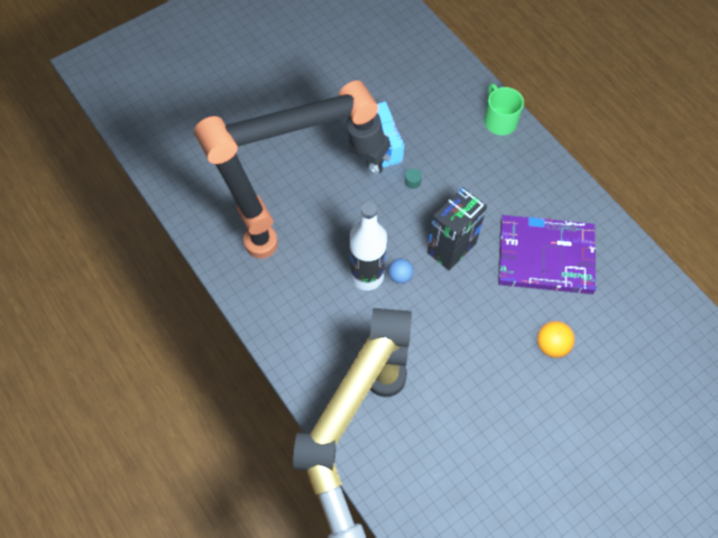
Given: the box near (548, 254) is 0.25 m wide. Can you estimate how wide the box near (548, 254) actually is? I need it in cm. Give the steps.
Real size ≈ 25.0 cm (your figure)
There's nothing to calculate: the width is 25.0 cm.
